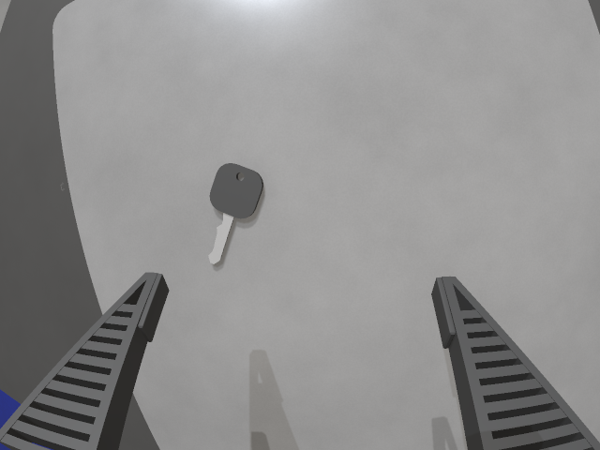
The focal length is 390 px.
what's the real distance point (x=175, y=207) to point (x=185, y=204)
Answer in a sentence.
The vector from point (x=175, y=207) to point (x=185, y=204) has a length of 5 millimeters.
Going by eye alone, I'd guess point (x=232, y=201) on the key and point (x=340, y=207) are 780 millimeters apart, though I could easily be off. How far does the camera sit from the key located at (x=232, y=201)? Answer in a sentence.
The distance between the lens and the key located at (x=232, y=201) is 177 millimeters.
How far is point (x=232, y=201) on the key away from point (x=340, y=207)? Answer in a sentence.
A straight line from point (x=232, y=201) on the key to point (x=340, y=207) would be 50 millimeters long.
